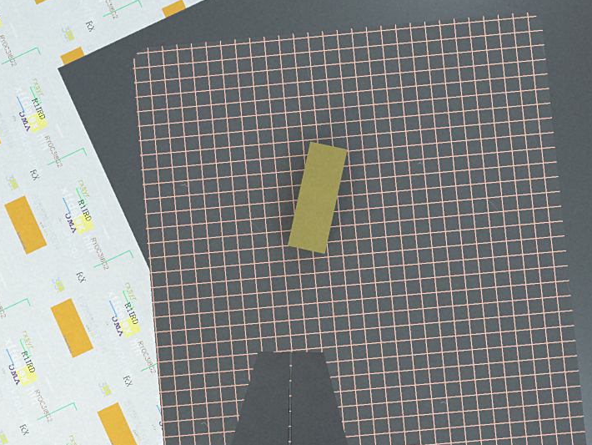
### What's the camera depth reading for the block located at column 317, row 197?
431 mm

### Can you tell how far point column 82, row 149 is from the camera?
1400 mm

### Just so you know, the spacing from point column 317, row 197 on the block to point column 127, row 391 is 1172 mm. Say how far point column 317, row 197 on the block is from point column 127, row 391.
1172 mm

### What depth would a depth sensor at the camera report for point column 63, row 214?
1396 mm

